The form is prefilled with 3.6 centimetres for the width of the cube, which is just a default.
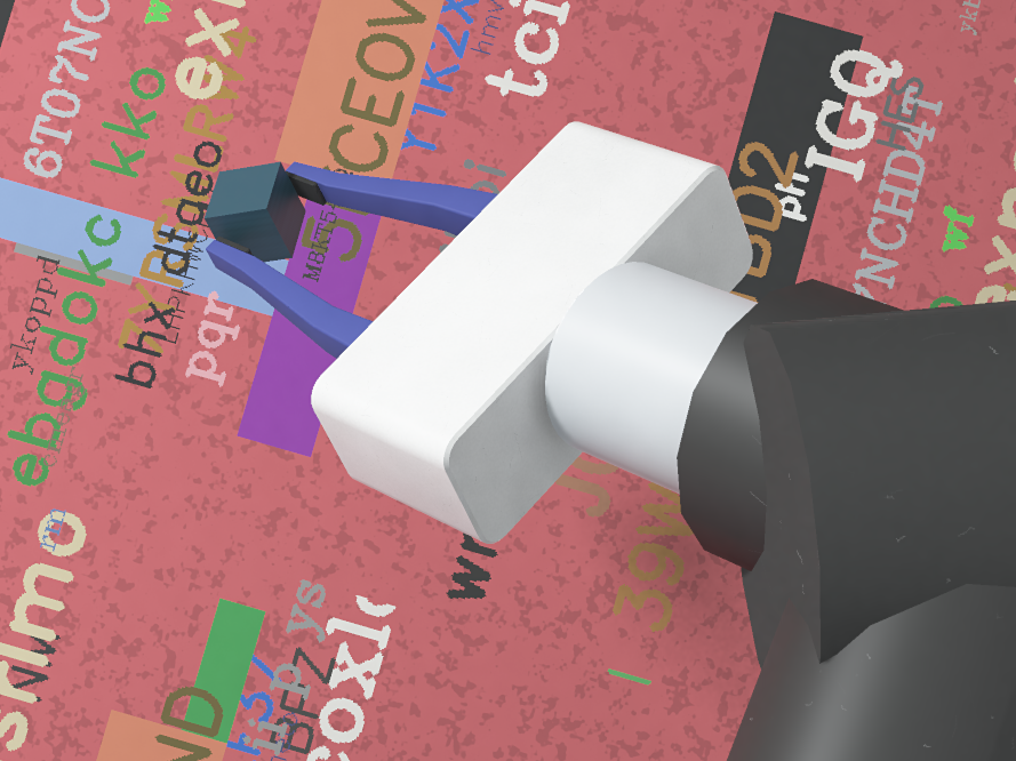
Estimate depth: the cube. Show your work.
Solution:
Actual size ~ 3.1 cm
Opposite edges: (212, 191), (301, 221)
Size in pixels = sqrt((301 - 212)**2 + (221 - 191)**2) = 94 px
Focal length ~ 2590 px
Depth = focal length * actual size / size in pixels = 2590 * 3.1 / 94 = 85.4 cm
